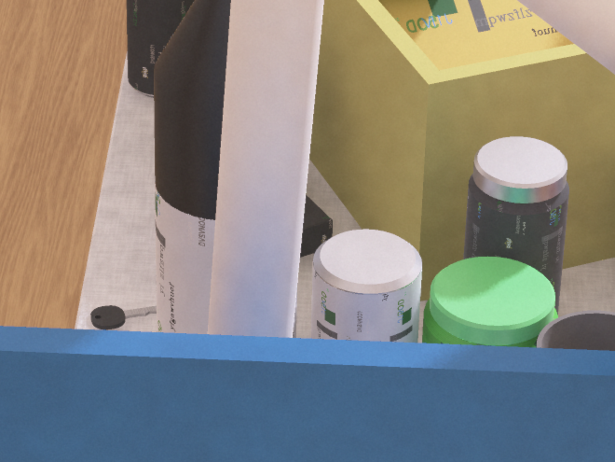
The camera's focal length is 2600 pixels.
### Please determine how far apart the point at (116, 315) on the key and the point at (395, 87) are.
0.24 m

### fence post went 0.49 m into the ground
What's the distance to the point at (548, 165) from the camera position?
1.61 m

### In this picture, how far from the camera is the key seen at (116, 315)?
1.72 m

